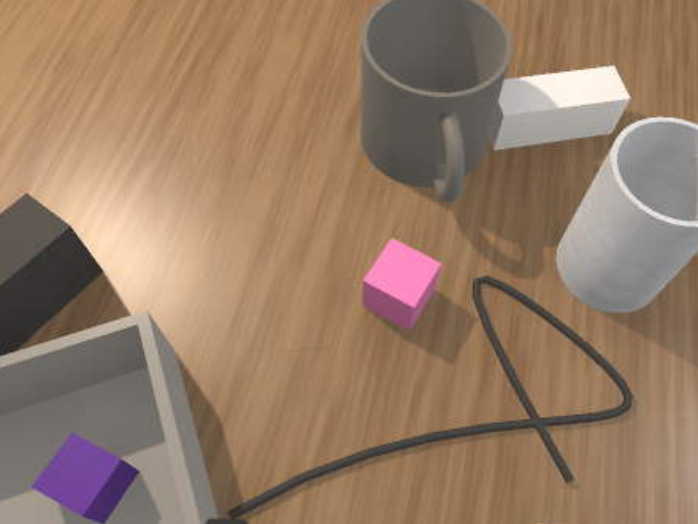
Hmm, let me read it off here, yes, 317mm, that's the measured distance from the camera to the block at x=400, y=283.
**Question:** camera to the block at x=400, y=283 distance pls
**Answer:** 317mm.

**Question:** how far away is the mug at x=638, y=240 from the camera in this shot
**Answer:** 281mm.

